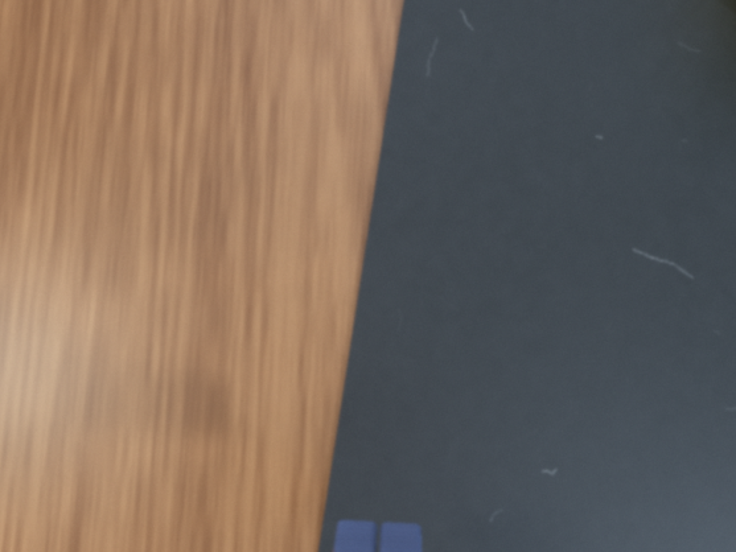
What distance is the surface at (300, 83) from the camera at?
23 cm
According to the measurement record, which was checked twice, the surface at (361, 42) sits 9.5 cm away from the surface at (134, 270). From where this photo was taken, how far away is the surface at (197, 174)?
22.3 cm
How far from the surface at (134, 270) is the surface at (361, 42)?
9.5 cm
